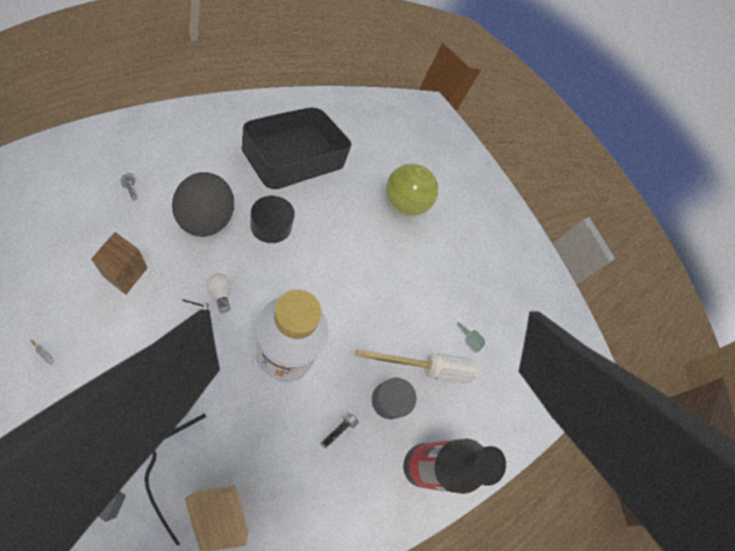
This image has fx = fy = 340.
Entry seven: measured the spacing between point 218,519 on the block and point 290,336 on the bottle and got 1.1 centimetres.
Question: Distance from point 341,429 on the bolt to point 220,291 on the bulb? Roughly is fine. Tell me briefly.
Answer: 17 centimetres

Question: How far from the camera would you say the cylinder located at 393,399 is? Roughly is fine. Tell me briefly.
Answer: The depth is 30 centimetres.

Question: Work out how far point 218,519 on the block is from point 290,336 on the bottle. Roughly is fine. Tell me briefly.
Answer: About 15 centimetres, going by the photo. Is 1.1 centimetres a typo?

